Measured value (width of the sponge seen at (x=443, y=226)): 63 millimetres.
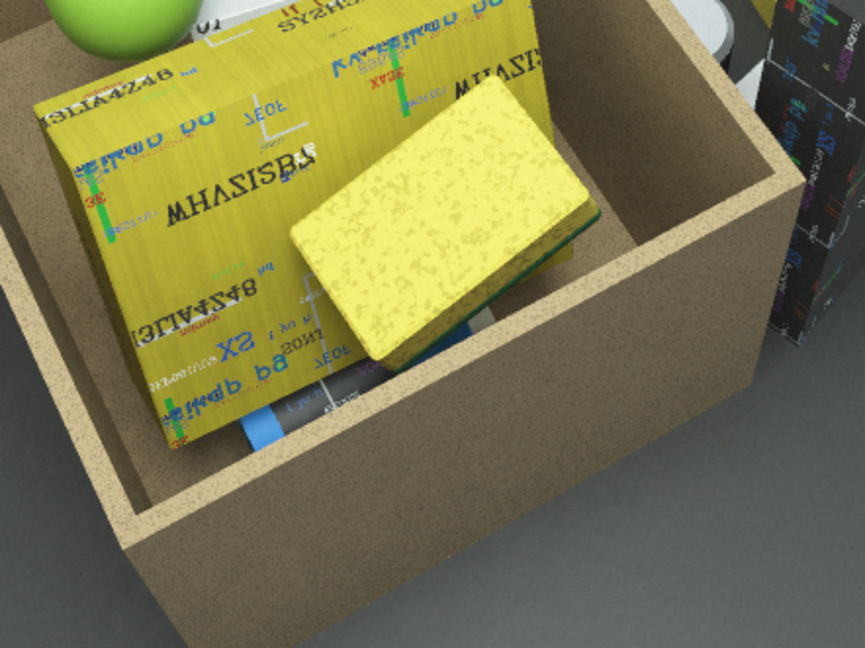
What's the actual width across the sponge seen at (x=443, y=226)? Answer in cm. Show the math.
True size = 6.3 cm (as stated)
No estimate is needed, so the answer is 6.3 cm.
